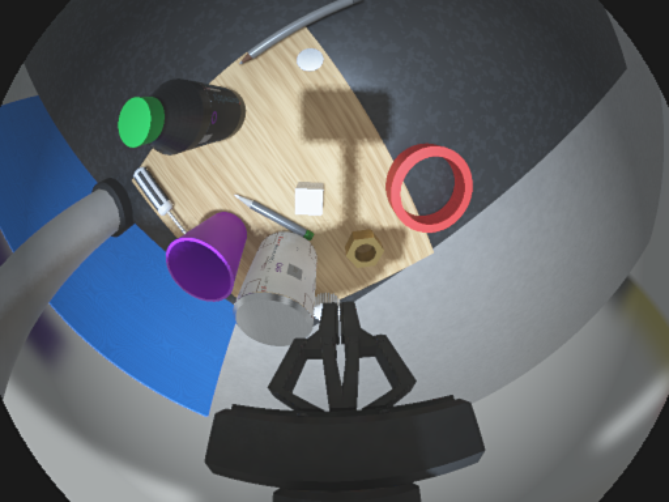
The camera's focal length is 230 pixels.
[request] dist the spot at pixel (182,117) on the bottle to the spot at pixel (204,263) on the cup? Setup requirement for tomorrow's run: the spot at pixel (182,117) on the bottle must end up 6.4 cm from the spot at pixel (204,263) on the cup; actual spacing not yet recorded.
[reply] That's roughly 17.6 cm.
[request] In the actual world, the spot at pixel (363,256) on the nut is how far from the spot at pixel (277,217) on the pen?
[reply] It's about 11.1 cm.
